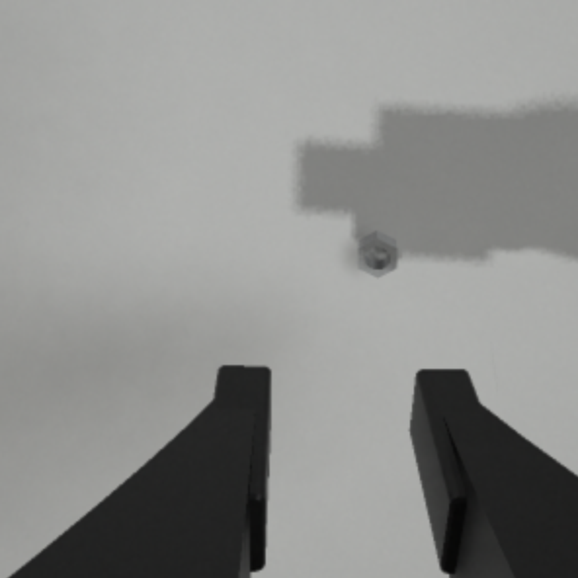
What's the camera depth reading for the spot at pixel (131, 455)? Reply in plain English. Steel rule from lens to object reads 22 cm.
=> The range from the camera to the spot at pixel (131, 455) is 22 cm.
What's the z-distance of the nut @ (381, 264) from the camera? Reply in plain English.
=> Seen from the camera, the nut @ (381, 264) lies at a depth of 17.7 cm.
